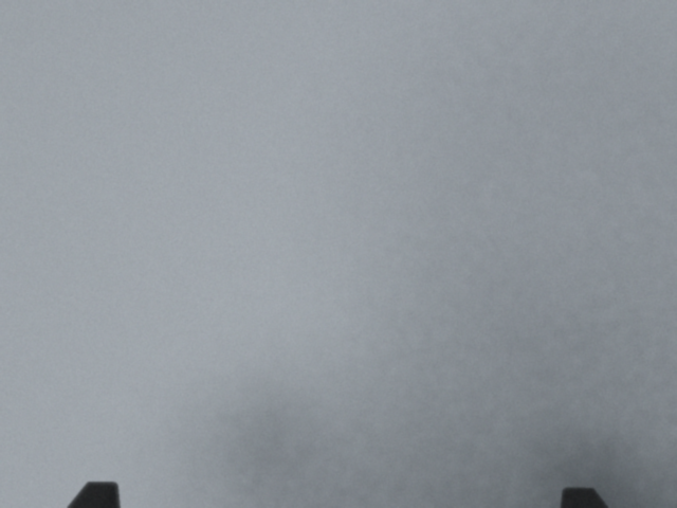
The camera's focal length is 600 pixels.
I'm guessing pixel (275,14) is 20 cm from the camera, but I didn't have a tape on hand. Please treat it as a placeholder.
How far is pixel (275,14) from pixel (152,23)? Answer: Looks like 4 cm.
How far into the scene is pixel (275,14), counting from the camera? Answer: 17 cm from the camera.
